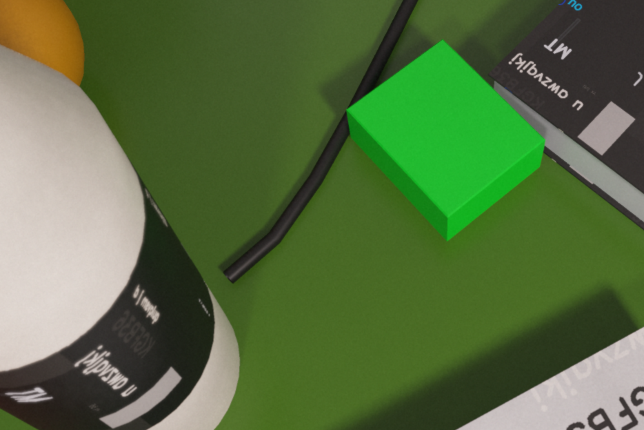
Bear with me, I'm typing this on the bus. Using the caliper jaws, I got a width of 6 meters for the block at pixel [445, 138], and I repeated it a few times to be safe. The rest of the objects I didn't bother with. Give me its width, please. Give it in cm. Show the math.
6 meters can't be right, so I'll go by the picture.
Depth ≈ 33.4 cm
Opposite edges: (391, 77), (501, 196)
Apparent size = √((501 - 391)² + (196 - 77)²) = 162 px
Focal length ≈ 1010 px
True size = depth · apparent size / focal length = 33.4 · 162 / 1010 = 5.4 cm
